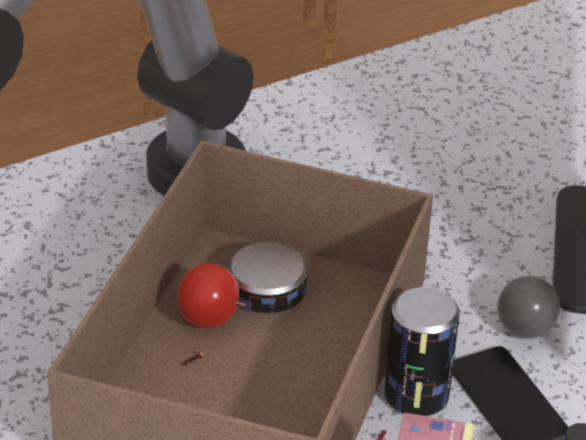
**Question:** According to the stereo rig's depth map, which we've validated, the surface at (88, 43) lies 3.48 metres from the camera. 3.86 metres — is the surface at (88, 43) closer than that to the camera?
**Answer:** Yes.

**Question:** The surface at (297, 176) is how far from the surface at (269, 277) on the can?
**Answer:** 0.1 metres.

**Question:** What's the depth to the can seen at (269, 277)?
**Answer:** 1.58 metres.

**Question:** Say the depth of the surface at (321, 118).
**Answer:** 1.85 metres.

